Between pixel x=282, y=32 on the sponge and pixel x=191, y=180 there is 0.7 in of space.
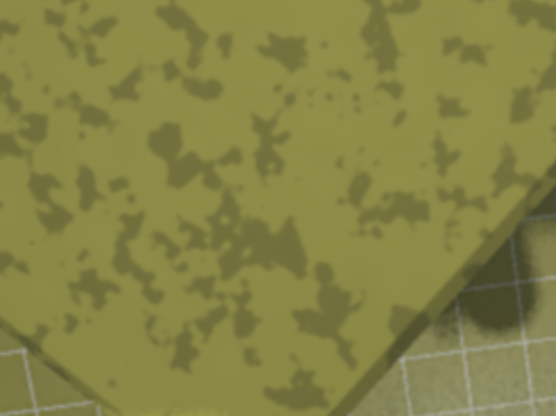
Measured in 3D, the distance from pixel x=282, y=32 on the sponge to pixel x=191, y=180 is 0.7 in.
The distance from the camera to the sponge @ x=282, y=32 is 4.3 in.
